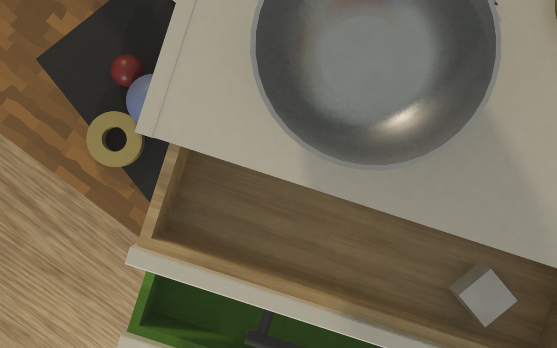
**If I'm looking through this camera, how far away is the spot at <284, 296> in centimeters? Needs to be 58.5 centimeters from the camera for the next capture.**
46.1

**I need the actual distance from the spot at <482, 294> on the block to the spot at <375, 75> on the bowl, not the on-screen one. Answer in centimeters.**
18.4

